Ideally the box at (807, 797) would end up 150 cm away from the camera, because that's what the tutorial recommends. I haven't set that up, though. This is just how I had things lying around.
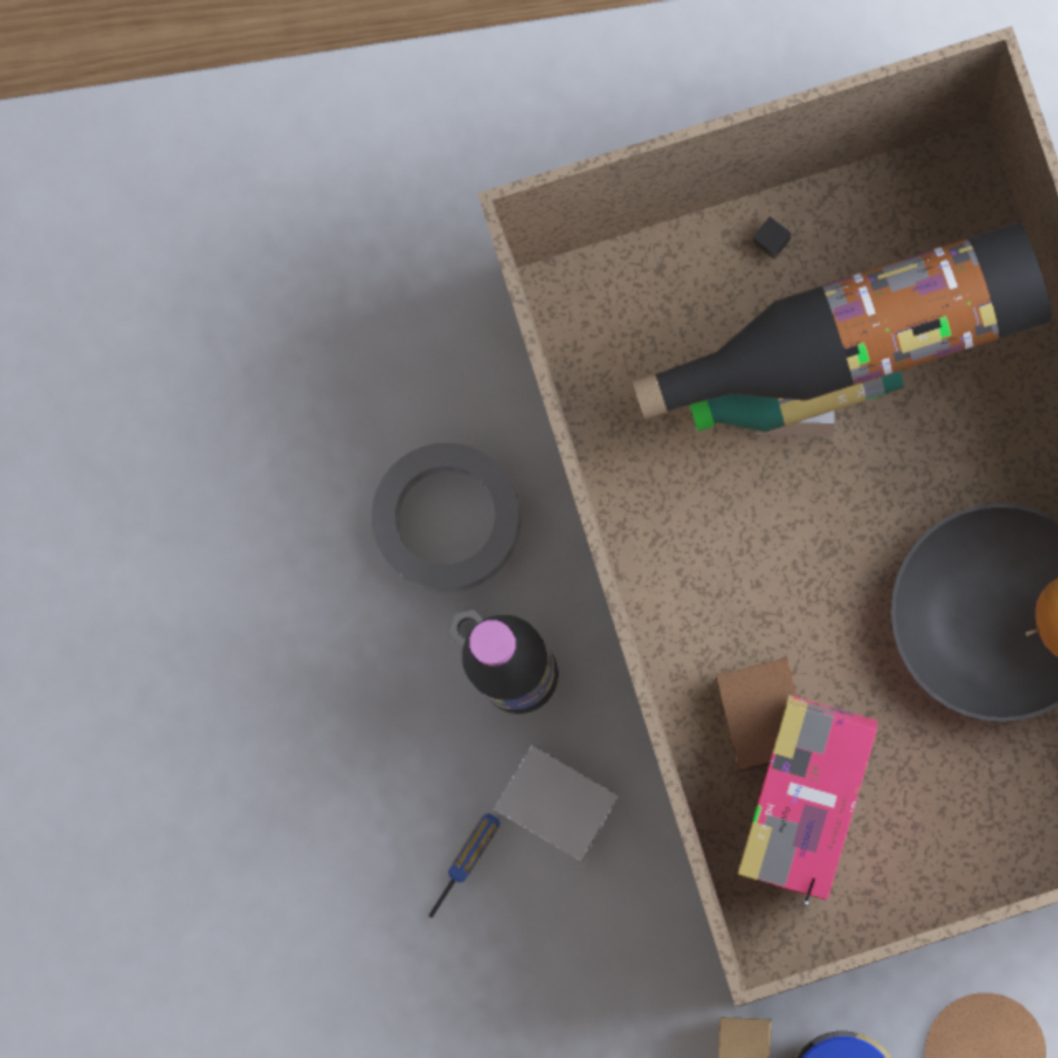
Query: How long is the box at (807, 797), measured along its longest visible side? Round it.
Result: approx. 14 cm
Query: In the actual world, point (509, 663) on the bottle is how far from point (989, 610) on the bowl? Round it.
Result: approx. 40 cm
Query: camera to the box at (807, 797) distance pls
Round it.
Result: approx. 237 cm
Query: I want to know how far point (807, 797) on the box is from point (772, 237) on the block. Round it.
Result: approx. 44 cm
